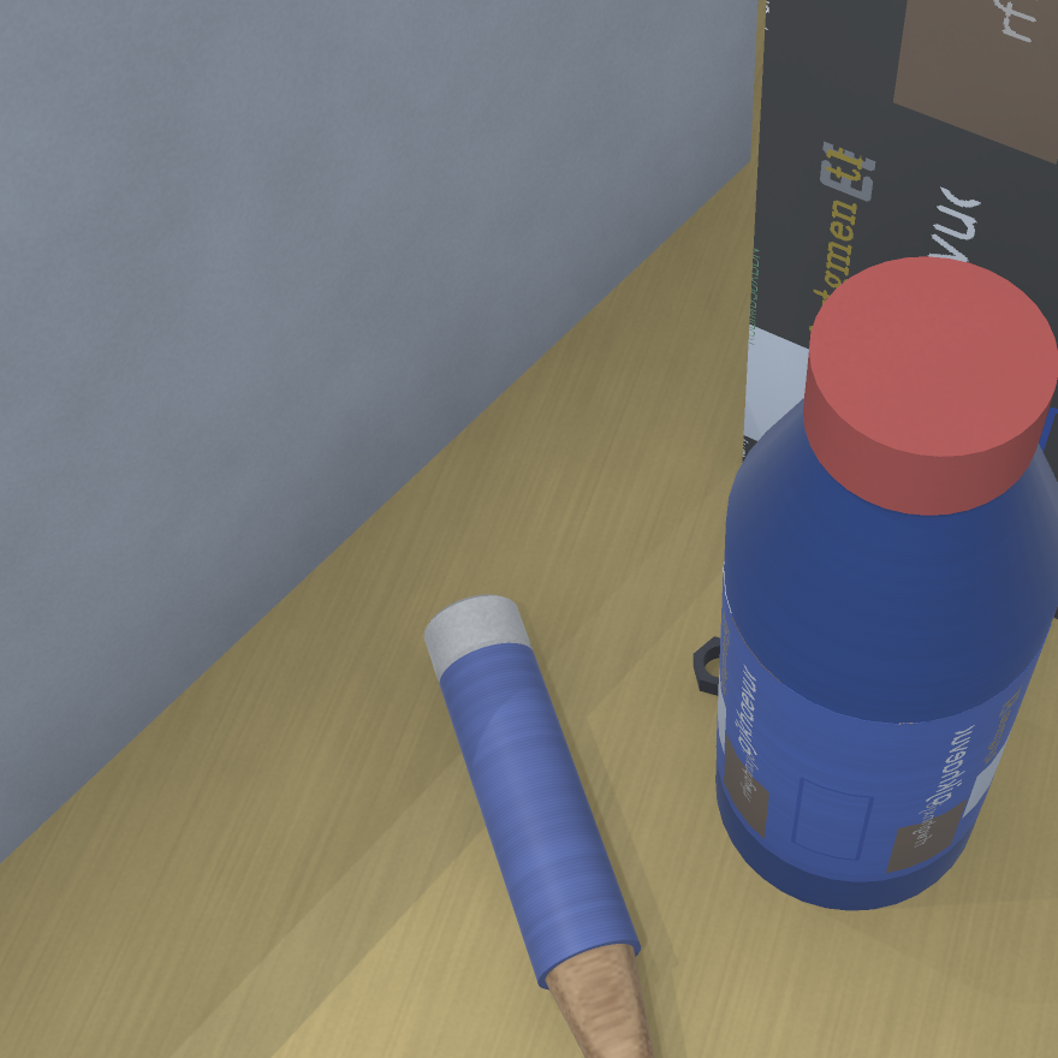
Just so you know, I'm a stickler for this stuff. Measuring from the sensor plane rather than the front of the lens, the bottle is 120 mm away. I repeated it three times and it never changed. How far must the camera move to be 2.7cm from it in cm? 9.3
